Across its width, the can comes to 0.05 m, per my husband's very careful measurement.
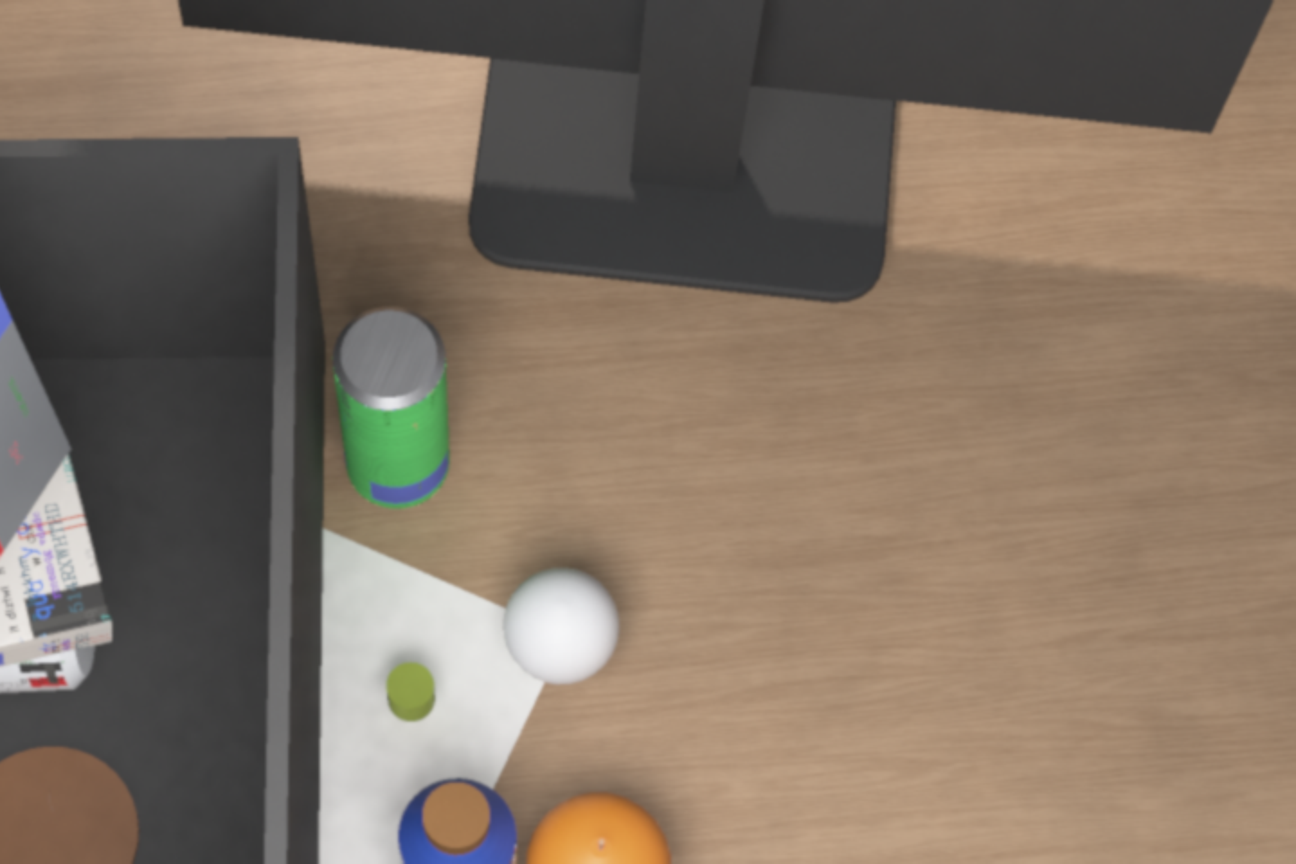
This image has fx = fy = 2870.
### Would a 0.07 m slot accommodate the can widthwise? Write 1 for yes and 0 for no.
1

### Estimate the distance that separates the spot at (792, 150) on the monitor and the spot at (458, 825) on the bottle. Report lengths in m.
0.43 m

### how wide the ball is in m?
0.05 m

